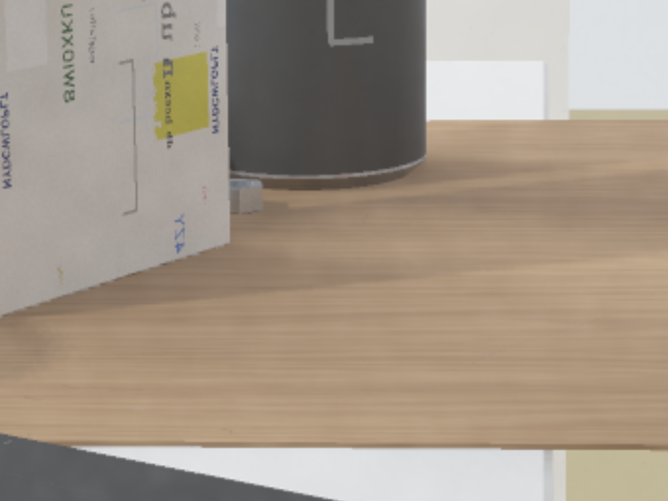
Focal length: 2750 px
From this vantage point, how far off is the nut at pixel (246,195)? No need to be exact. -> The nut at pixel (246,195) sits about 72 centimetres away.
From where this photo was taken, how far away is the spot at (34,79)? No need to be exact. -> Maybe 62 centimetres.
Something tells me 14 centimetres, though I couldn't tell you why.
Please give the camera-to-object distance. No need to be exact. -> Around 62 centimetres.
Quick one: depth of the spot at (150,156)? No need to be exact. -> The camera is 66 centimetres from the spot at (150,156).
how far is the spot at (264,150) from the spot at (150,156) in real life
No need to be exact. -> It comes to 9 centimetres.
